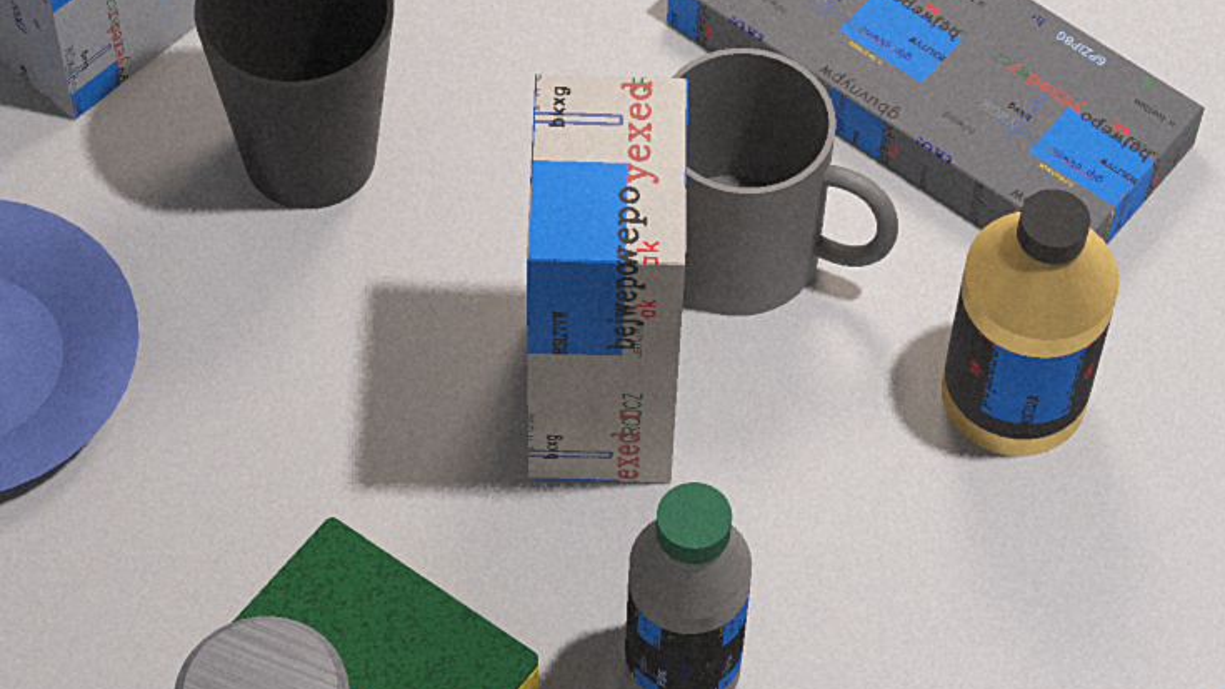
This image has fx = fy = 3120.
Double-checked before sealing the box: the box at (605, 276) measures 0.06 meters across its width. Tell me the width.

The box at (605, 276) has a width of 0.06 meters.

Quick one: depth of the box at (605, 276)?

The range from the camera to the box at (605, 276) is 1.2 meters.

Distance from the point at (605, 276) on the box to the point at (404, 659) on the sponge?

The distance from the point at (404, 659) on the sponge to the point at (605, 276) on the box is 0.18 meters.

